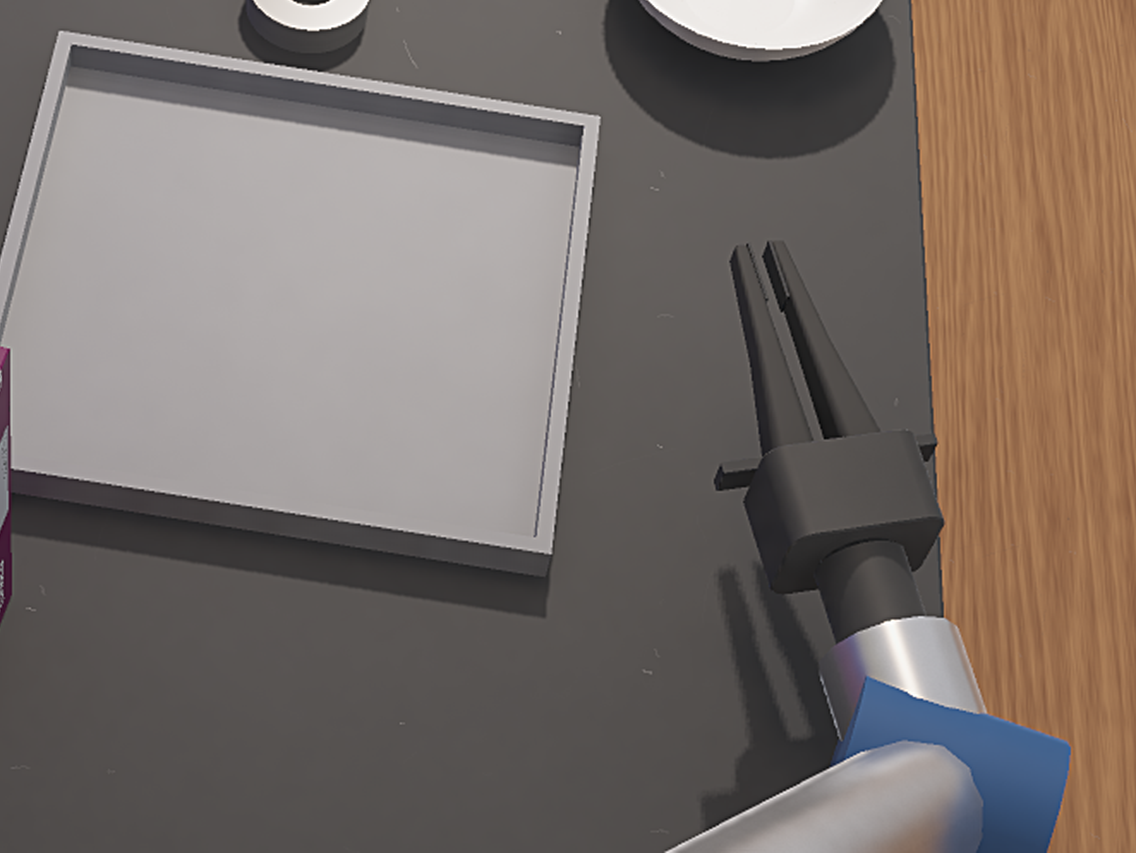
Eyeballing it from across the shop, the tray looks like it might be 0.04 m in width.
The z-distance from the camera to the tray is 1.53 m.
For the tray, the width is 0.28 m.
